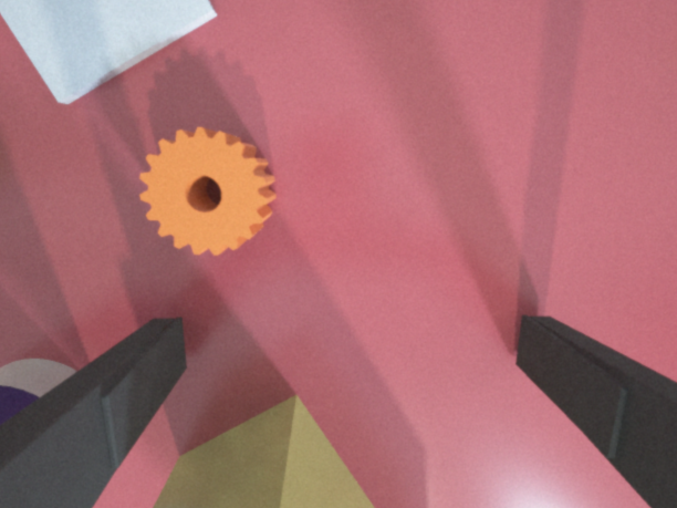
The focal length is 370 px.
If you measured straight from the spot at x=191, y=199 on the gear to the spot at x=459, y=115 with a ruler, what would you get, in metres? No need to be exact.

0.08 meters.

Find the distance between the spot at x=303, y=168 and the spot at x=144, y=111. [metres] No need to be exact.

0.05 meters.

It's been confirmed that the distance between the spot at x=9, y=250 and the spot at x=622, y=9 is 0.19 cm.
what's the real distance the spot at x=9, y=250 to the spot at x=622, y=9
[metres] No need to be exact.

Roughly 0.19 meters. The 0.19 cm figure must have the wrong number or unit.

